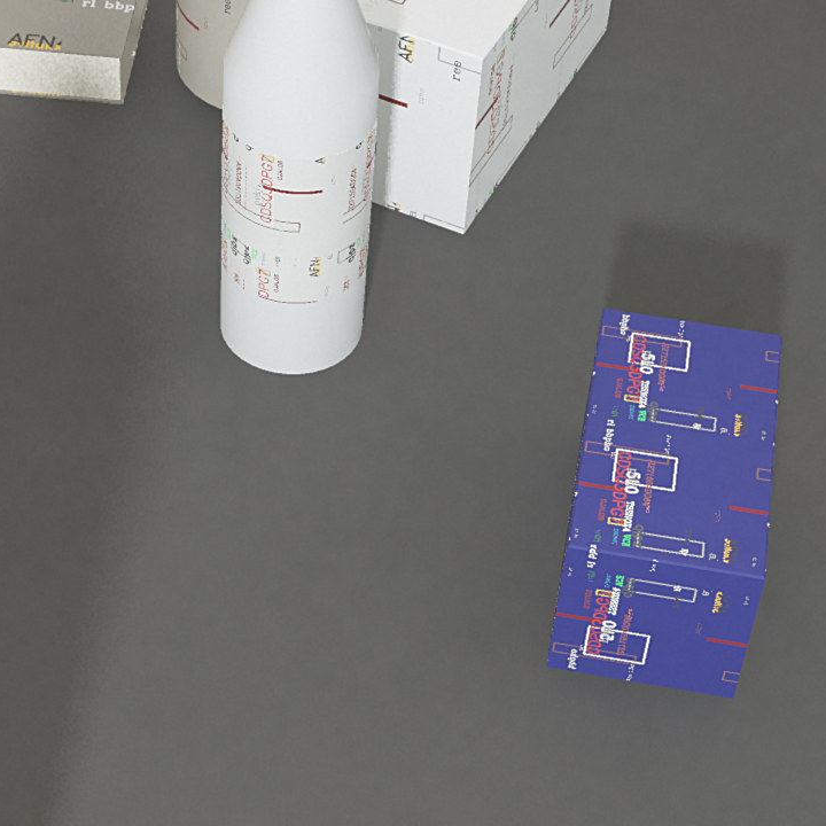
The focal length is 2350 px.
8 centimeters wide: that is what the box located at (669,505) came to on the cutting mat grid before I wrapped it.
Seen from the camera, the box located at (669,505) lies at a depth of 96 centimeters.
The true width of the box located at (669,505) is 8 centimeters.
